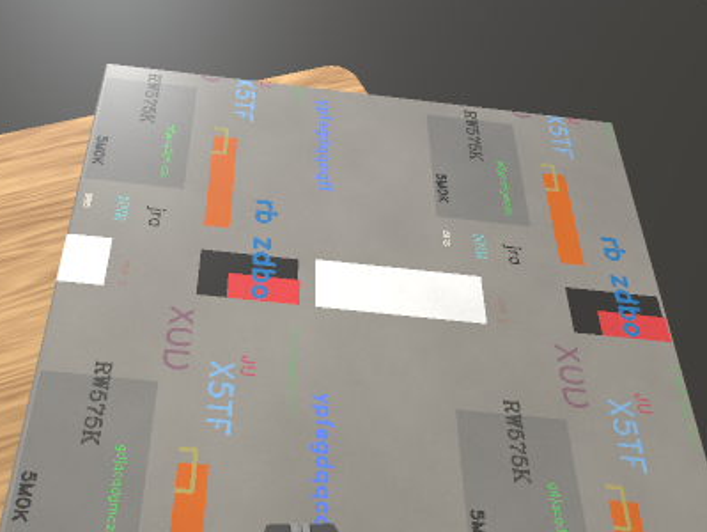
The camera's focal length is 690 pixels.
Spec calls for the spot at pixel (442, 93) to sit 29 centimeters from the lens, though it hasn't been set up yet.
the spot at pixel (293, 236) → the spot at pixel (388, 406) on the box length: 6.2 centimeters
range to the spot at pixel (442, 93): 34 centimeters
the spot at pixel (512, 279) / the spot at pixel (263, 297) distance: 8.1 centimeters
